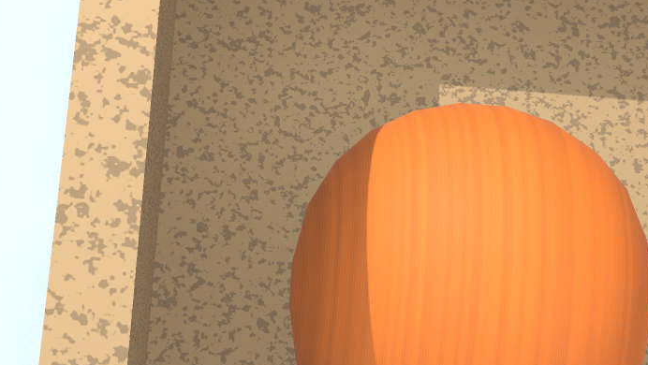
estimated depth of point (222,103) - 17.2 in
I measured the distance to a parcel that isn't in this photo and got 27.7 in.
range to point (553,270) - 13.7 in
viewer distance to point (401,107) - 17.4 in
